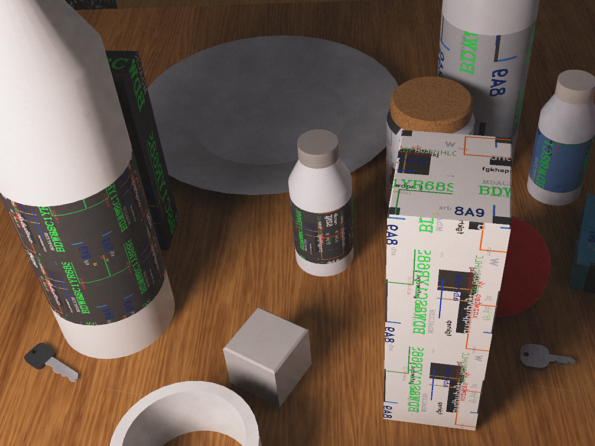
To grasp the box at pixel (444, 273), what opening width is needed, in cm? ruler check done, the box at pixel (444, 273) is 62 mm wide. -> 6.2 centimeters.
